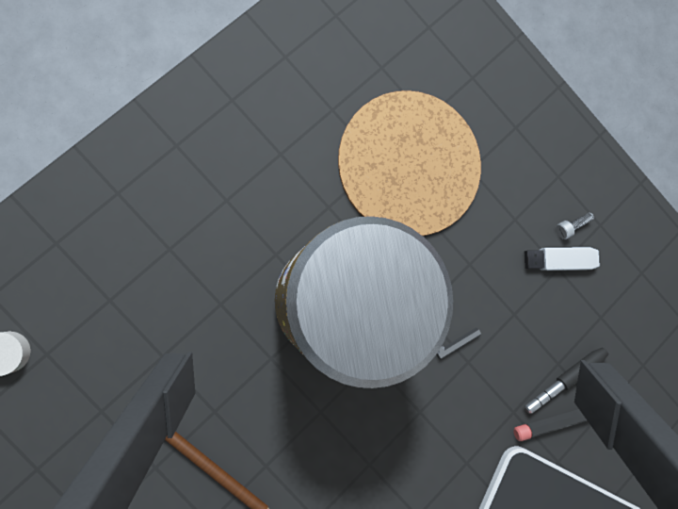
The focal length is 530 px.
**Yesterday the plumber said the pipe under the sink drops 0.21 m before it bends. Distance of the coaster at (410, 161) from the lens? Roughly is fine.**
0.35 m

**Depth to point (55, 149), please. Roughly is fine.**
1.2 m

